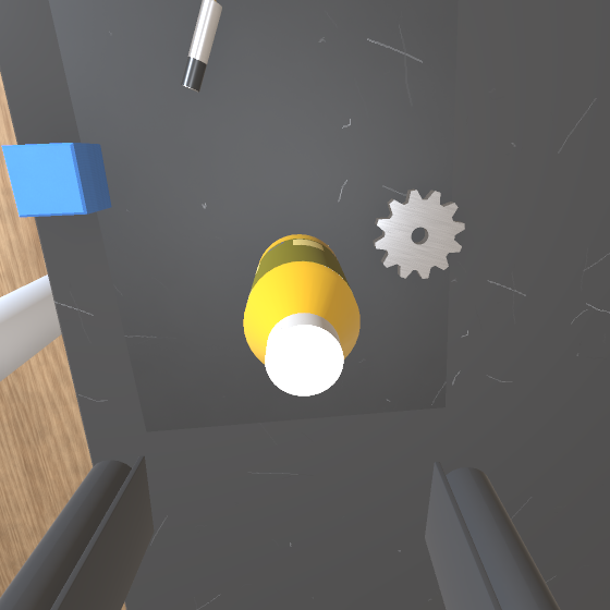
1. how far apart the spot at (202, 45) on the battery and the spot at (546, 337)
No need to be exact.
11 inches
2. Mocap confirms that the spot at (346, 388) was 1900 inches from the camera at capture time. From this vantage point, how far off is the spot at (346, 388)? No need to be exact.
Roughly 12 inches. The 1900 inches figure must have the wrong number or unit.
